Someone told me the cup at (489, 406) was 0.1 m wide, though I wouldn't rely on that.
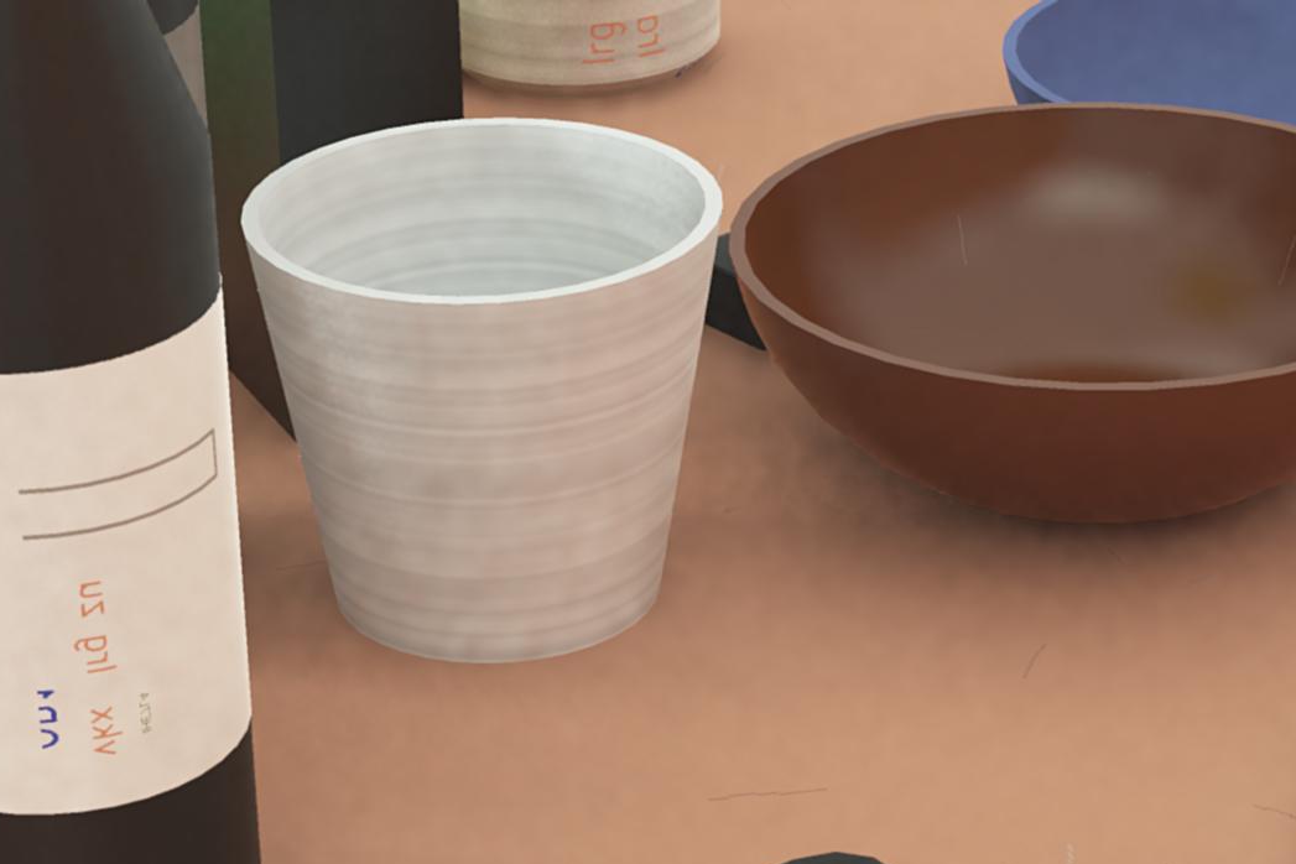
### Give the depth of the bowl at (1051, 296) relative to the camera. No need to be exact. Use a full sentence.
The z-distance from the camera to the bowl at (1051, 296) is 0.94 m.

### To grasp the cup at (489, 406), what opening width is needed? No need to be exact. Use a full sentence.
Width-wise, the cup at (489, 406) comes in at 0.08 m.

